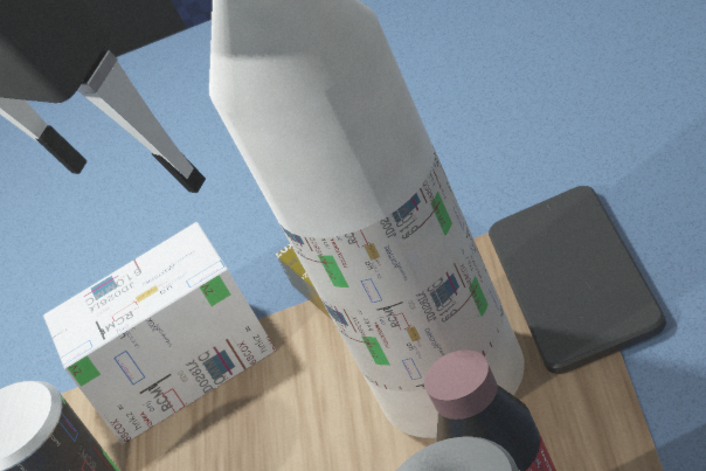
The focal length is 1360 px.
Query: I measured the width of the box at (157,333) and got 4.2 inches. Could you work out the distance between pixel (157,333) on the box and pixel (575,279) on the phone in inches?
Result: 9.3
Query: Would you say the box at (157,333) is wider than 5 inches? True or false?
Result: false
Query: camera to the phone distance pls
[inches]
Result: 29.1
